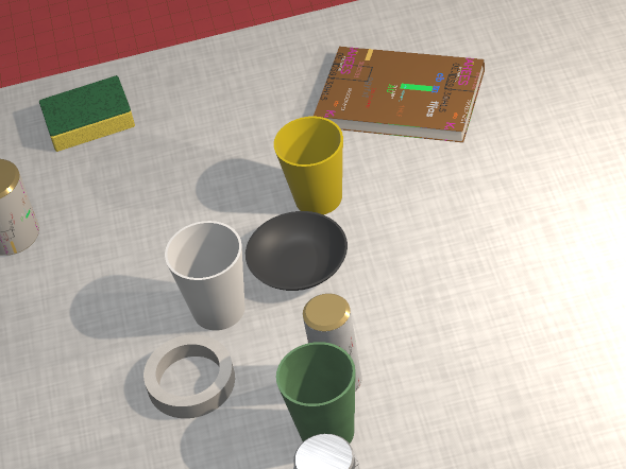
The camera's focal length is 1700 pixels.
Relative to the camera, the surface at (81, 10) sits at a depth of 351 cm.
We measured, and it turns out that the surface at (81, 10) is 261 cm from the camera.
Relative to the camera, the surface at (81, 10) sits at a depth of 261 cm.
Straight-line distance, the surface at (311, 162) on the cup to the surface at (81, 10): 110 cm.
